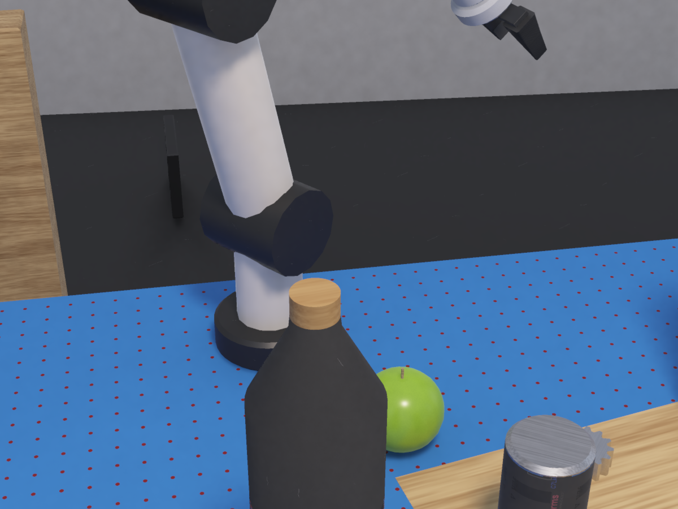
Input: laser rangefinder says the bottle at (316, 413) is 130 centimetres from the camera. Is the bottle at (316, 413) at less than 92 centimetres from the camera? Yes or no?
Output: No.
